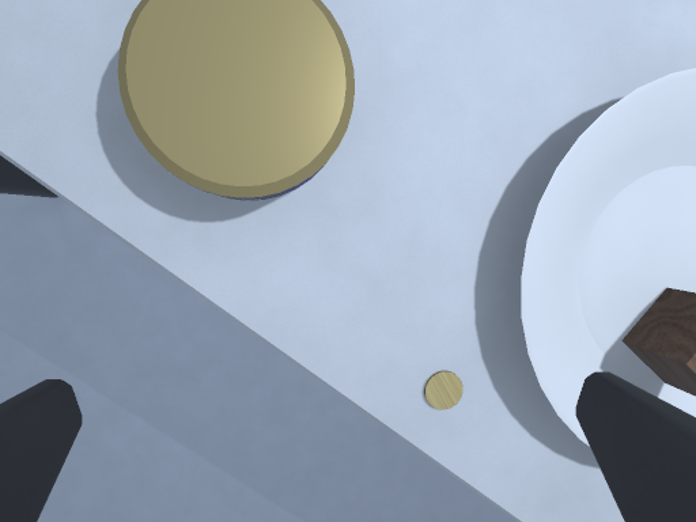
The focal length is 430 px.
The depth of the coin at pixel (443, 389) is 214 millimeters.
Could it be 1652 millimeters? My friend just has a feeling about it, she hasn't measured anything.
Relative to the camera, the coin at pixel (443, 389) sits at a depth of 214 millimeters.
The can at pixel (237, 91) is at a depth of 155 millimeters.
